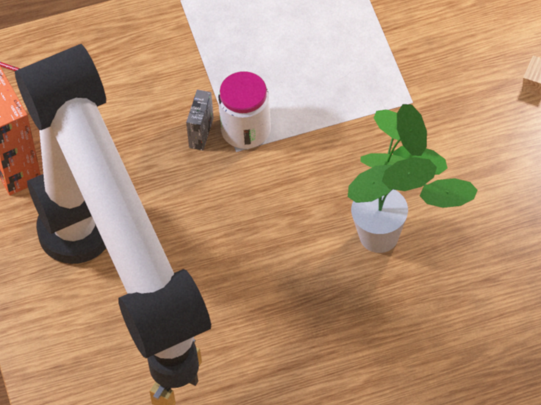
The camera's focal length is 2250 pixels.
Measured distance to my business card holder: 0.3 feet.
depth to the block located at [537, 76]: 13 feet
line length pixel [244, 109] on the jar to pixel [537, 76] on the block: 1.7 feet
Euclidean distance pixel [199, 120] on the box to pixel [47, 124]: 1.9 feet
